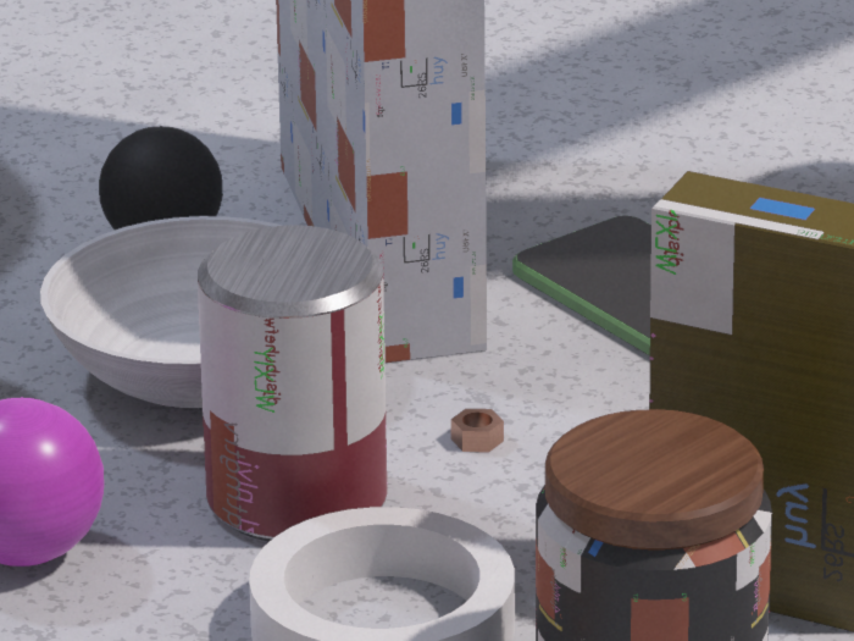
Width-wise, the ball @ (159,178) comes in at 0.05 meters.
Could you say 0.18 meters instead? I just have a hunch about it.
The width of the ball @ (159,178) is 0.05 meters.
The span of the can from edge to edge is 0.07 meters.
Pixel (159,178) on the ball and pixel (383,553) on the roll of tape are 0.29 meters apart.
